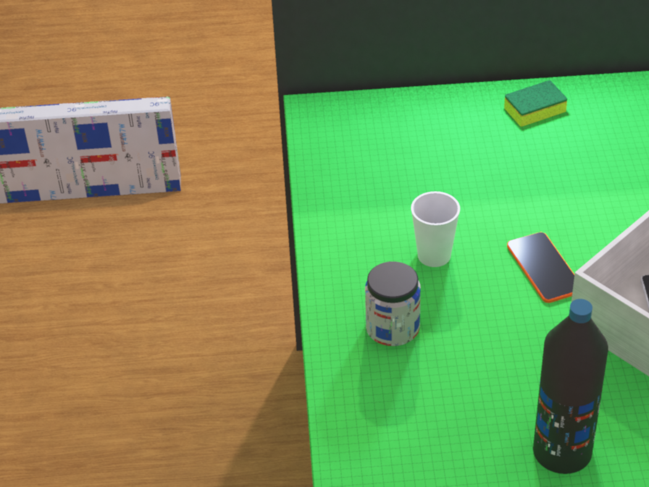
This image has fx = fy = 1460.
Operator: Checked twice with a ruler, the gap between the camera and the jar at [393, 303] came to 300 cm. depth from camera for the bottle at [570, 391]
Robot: 267 cm.
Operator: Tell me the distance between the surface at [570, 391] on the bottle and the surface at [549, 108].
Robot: 111 cm.
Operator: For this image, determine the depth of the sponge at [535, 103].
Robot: 359 cm.
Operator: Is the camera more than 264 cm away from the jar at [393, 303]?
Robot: Yes.
